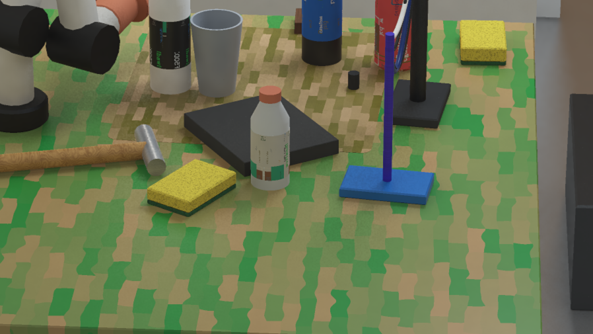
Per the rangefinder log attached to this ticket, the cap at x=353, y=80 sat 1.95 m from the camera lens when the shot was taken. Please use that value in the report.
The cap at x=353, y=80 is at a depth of 1.95 m.
